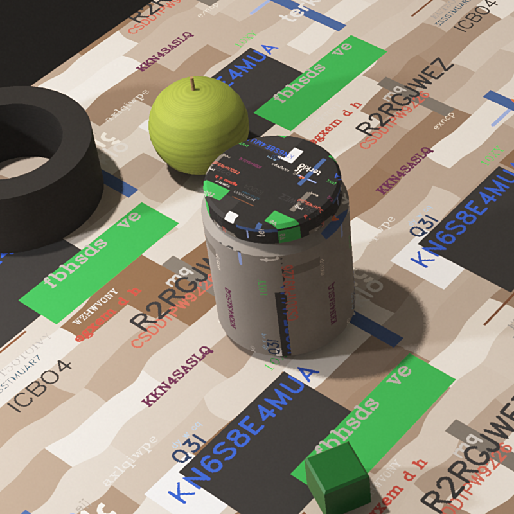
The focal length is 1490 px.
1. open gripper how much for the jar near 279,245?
~84 mm.
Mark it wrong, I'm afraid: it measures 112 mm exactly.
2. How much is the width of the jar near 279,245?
112 mm.
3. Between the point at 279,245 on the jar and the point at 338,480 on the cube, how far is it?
~180 mm.
